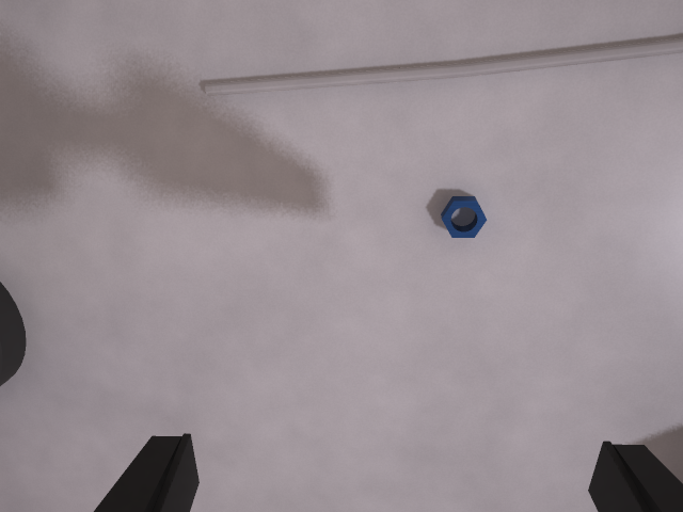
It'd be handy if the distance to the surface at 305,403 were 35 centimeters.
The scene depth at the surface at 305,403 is 26.7 centimeters.
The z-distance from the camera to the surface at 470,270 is 23 centimeters.
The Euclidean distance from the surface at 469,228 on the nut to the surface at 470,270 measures 2.2 centimeters.
